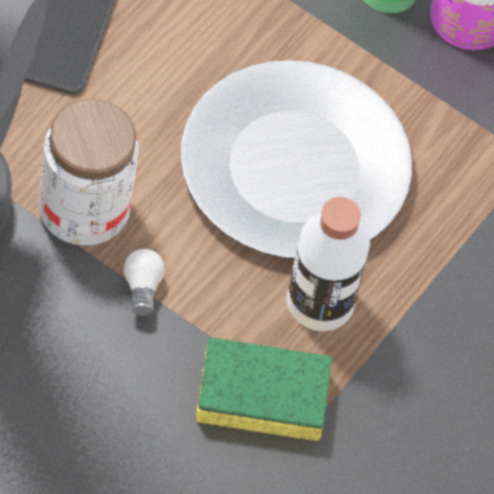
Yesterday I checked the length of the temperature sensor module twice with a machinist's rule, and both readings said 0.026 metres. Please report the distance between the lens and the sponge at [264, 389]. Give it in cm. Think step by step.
Physical span ≈ 9.3 cm
Endpoints: (203, 379), (325, 398)
Span in pixels = √((325 − 203)² + (398 − 379)²) = 123 px
Focal length ≈ 3960 px
Distance = focal length × physical span / span in pixels = 3960 × 9.3 / 123 = 299.4 cm
